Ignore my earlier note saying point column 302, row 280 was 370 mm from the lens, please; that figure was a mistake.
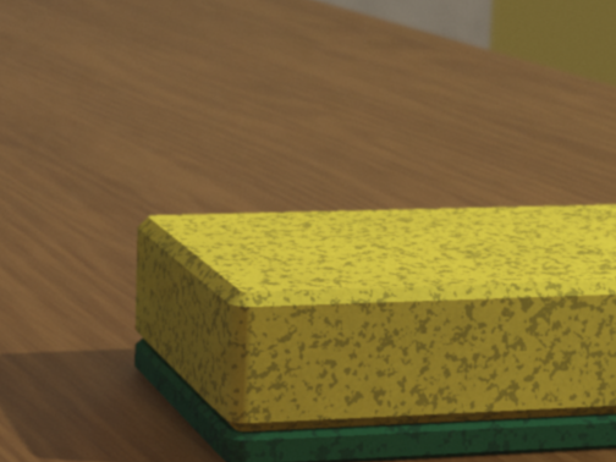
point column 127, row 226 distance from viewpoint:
612 mm
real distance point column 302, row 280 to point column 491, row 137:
349 mm
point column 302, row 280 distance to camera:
423 mm
